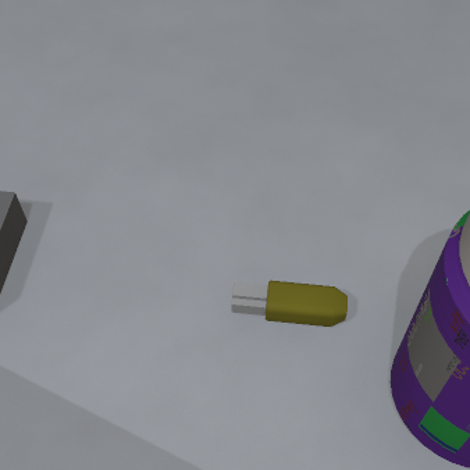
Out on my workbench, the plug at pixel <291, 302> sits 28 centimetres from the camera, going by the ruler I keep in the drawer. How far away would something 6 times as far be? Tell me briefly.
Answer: Going by the figure you gave, it's 168 centimetres.
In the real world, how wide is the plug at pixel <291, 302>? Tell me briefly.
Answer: 1.7 centimetres
